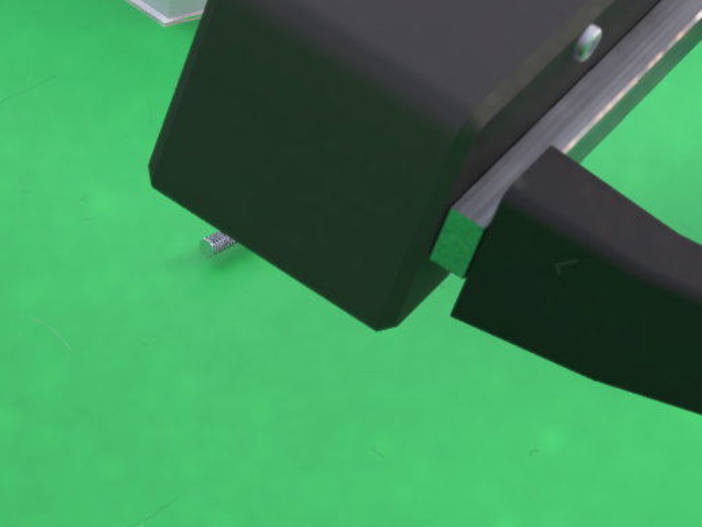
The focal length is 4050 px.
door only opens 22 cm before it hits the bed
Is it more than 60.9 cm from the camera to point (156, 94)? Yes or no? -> yes
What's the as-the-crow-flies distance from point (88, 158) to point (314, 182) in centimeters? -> 32.2 cm
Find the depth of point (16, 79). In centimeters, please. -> 86.1 cm
